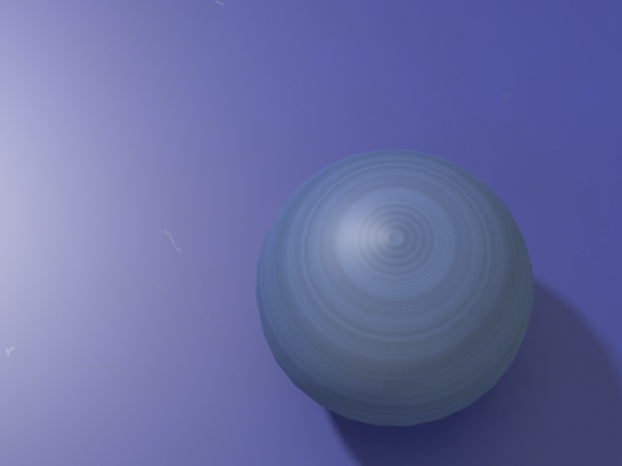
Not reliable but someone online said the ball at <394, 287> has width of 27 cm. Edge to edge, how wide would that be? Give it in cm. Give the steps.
Depth ≈ 34.0 cm
Edge pixels: (260, 316), (529, 258)
Apparent size = √((529 − 260)² + (316 − 258)²) = 275 px
Focal length ≈ 1460 px
True size = depth × apparent size ÷ focal length = 34.0 × 275 ÷ 1460 = 6.4 cm
